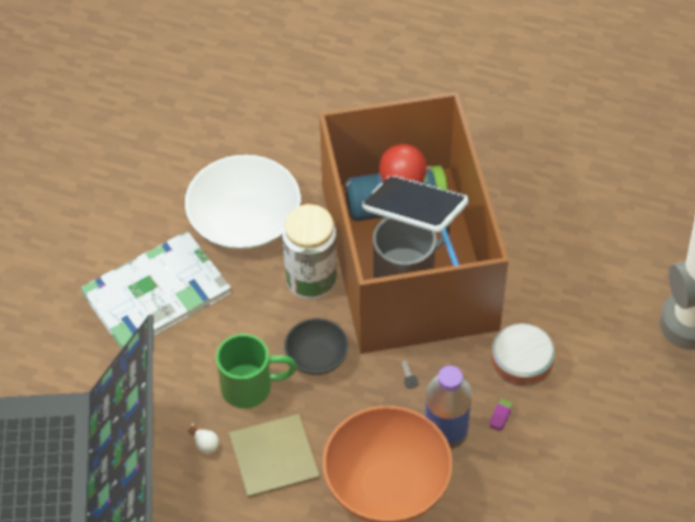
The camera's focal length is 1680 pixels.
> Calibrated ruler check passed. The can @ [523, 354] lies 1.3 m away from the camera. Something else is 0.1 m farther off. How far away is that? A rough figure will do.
It works out to 1.4 m.
